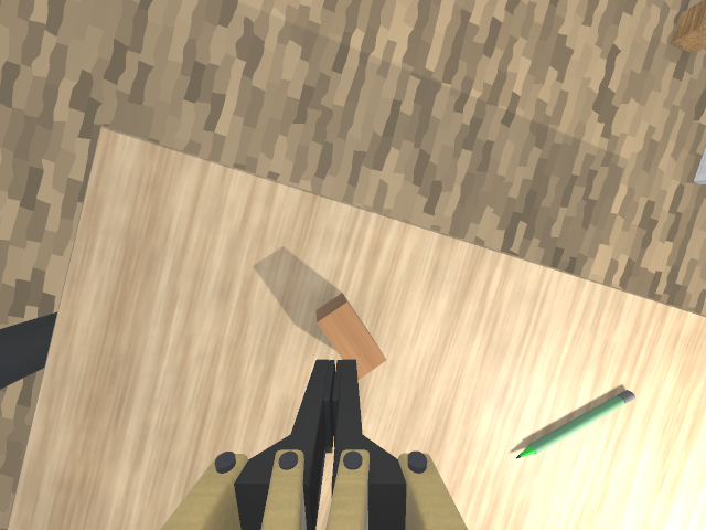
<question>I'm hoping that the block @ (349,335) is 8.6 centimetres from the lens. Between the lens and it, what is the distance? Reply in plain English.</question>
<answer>Looks like 23.5 centimetres.</answer>
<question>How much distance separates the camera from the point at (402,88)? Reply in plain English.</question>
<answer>Approximately 100.3 centimetres.</answer>
